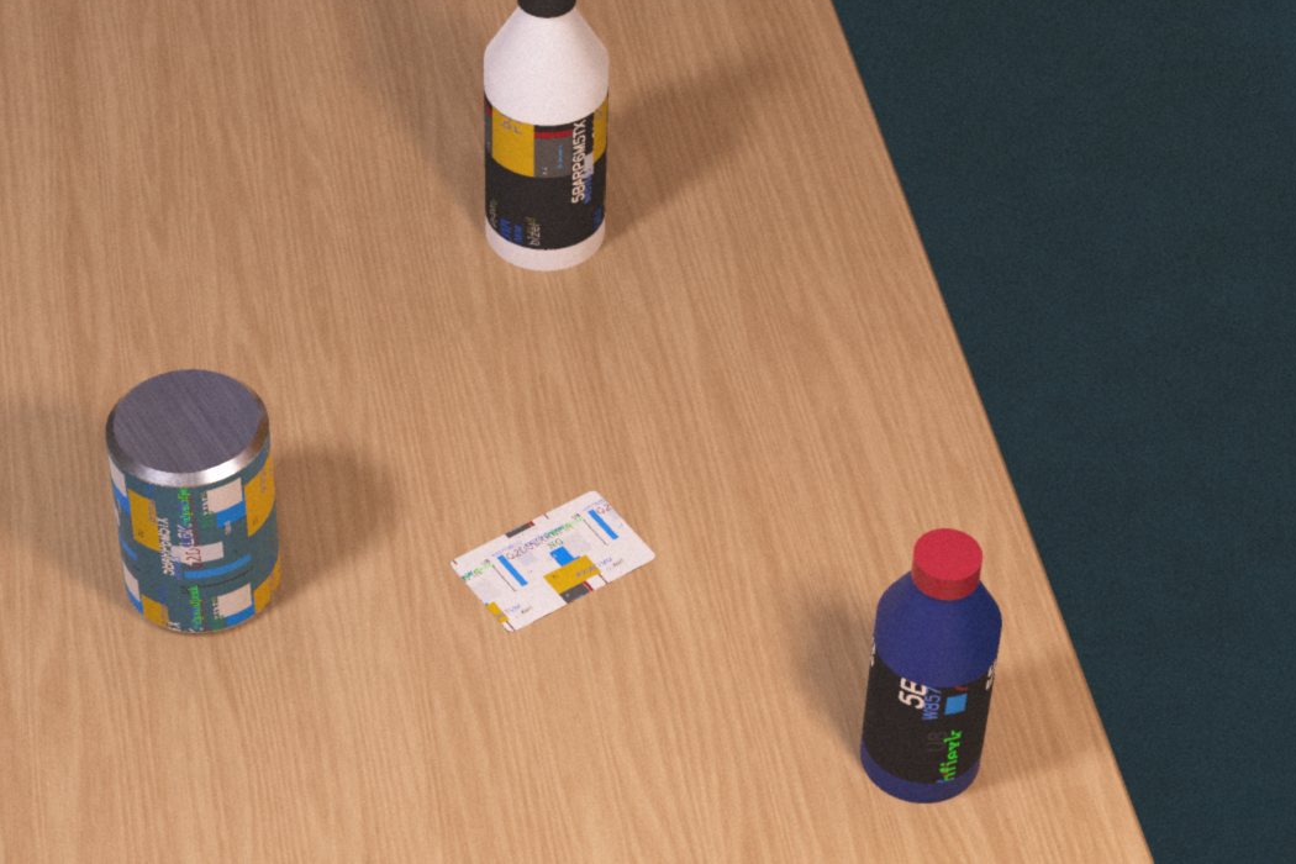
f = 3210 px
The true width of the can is 0.07 metres.
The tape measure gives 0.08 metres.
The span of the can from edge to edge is 0.08 metres.
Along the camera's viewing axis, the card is 1.71 metres out.
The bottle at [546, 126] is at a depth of 1.8 metres.
